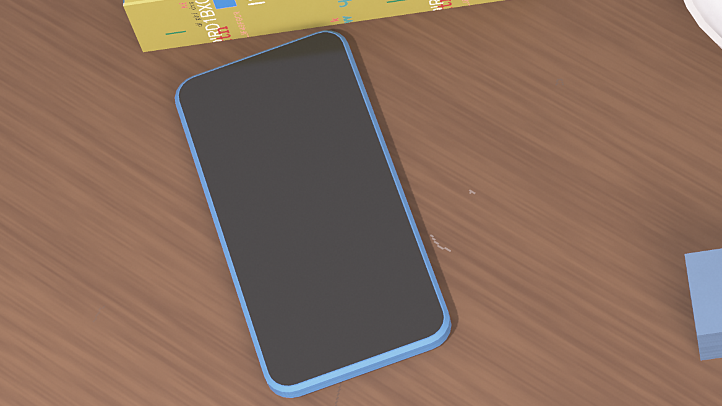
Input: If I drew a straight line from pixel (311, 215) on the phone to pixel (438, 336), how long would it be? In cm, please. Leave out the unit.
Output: 7.7
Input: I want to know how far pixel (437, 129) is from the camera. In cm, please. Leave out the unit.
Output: 112.3
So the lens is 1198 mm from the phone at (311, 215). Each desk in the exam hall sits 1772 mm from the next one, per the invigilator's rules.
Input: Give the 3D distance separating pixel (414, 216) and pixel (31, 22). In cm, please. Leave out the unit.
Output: 21.6
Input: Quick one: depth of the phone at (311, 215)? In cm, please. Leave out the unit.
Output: 119.8
